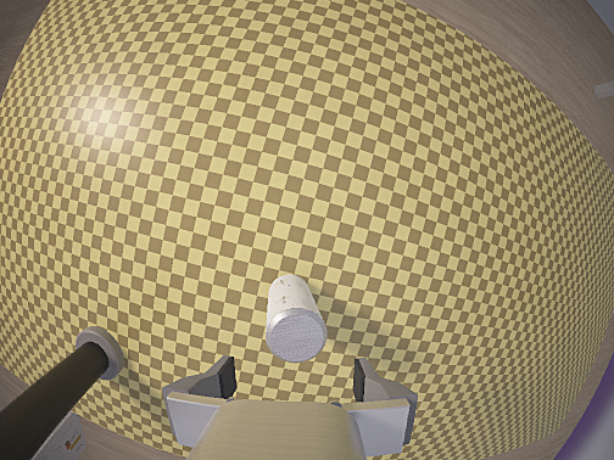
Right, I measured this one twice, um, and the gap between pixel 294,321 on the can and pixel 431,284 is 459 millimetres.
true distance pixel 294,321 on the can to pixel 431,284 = 459 millimetres
